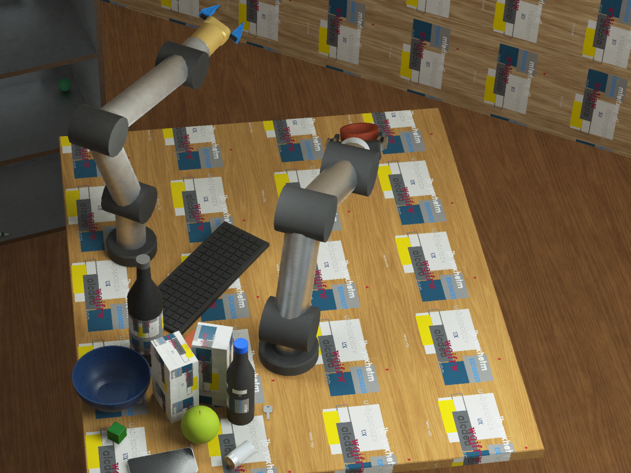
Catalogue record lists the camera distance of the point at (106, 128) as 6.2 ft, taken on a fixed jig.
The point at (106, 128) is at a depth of 6.2 ft.
